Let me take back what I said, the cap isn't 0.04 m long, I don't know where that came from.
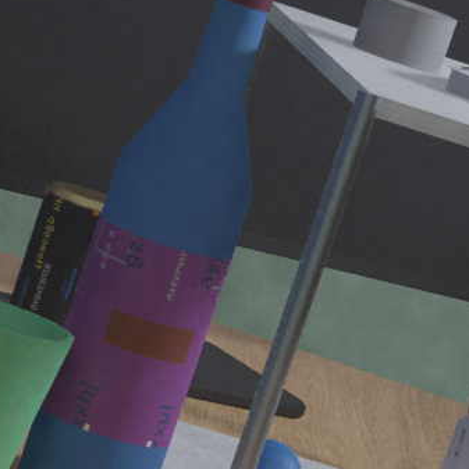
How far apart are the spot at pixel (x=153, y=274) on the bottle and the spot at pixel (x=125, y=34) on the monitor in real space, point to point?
0.45 m
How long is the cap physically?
0.05 m
